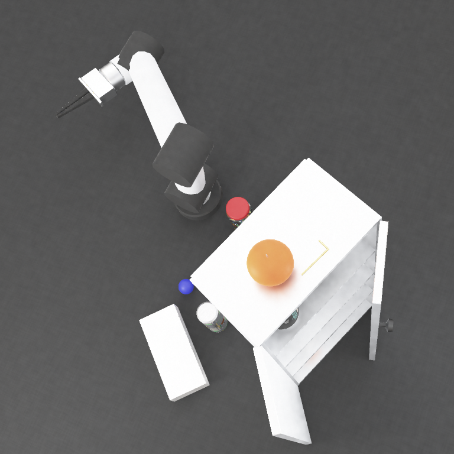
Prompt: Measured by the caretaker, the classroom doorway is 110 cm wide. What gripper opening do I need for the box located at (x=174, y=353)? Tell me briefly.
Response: Something like 10.3 cm.

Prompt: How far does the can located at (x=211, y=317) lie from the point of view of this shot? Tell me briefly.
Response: 167 cm.

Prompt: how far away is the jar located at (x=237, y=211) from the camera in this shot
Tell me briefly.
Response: Approximately 173.7 cm.

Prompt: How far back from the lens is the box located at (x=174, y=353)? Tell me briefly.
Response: Around 175.1 cm.

